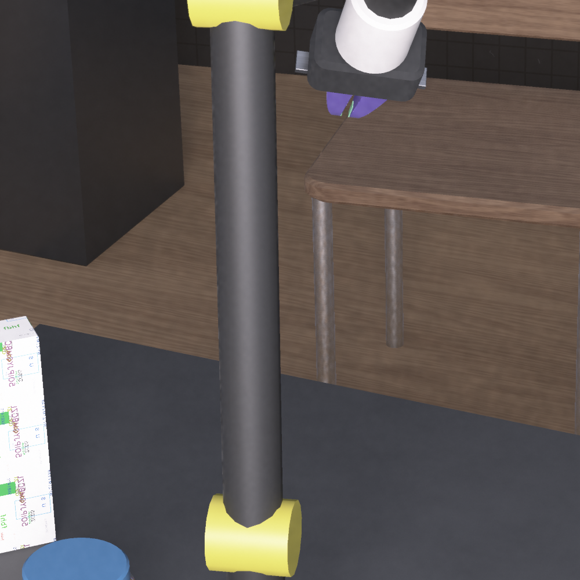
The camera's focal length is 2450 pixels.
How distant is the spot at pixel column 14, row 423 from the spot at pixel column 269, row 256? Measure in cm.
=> ~44 cm.
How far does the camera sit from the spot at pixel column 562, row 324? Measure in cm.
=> ~399 cm.
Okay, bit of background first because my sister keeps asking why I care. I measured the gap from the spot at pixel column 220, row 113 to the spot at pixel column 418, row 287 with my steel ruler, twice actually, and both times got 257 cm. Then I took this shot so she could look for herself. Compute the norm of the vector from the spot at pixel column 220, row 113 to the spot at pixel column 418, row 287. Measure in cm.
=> 257 cm.
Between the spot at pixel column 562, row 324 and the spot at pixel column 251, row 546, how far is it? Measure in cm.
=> ~237 cm.
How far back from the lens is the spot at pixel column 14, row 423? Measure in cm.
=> ~193 cm.
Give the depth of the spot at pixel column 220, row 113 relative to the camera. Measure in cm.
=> ~153 cm.
